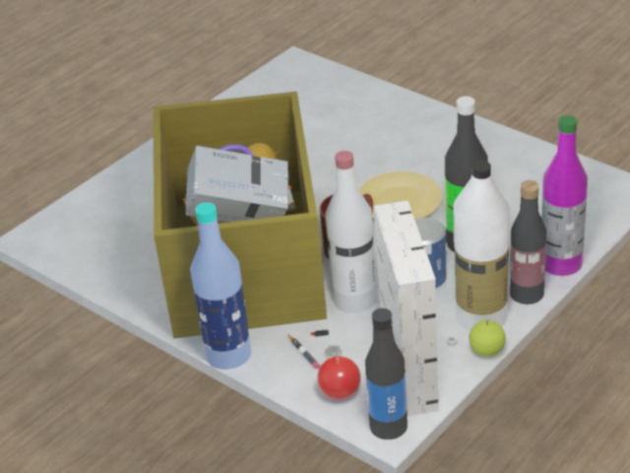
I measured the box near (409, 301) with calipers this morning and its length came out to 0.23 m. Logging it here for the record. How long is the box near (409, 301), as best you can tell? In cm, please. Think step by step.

Physical size = 23.0 cm (from the question)
Answer: 23.0 cm
